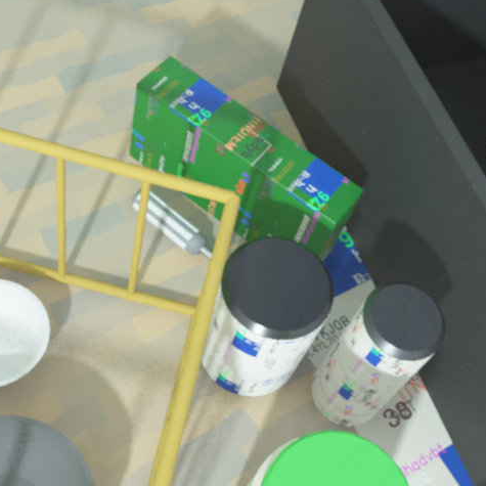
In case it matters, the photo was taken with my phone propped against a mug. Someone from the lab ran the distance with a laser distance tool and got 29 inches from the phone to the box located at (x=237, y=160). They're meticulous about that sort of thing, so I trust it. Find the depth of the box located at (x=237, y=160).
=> 29 inches.
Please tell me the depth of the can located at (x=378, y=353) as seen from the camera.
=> 24.1 inches.
